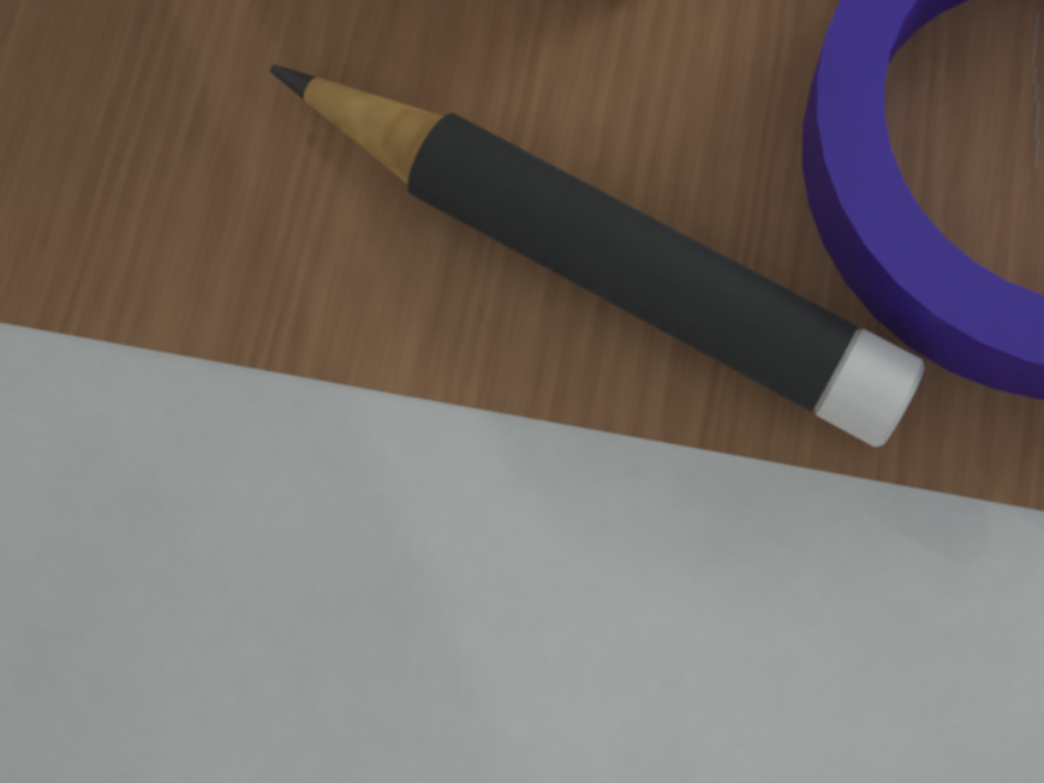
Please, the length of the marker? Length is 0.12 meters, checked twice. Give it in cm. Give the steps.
Real size = 12.0 cm (given)
There's nothing to calculate: the length is 12.0 cm.
